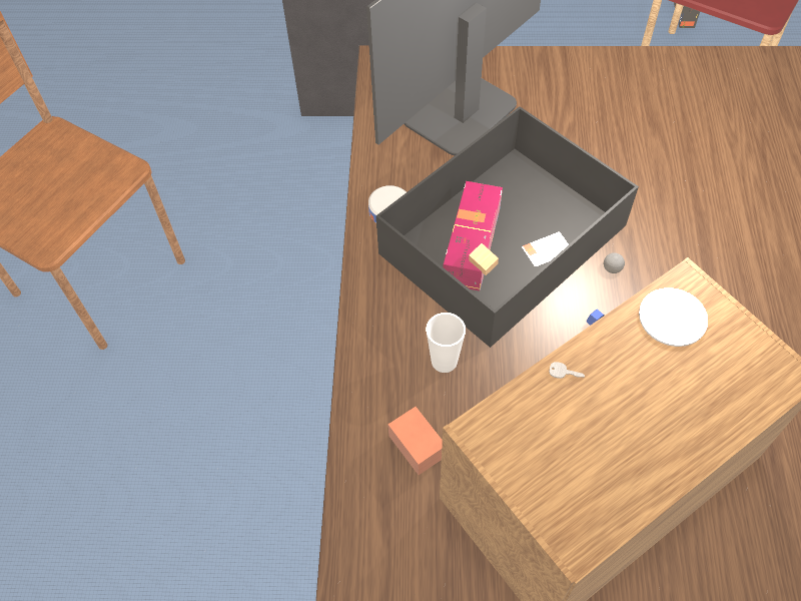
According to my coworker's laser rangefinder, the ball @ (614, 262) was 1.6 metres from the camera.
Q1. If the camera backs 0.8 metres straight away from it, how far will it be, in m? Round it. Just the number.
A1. 2.4

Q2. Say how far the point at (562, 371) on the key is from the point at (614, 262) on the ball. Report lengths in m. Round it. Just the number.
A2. 0.5

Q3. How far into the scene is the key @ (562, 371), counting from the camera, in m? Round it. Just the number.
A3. 1.2

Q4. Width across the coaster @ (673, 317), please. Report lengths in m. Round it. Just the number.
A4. 0.1

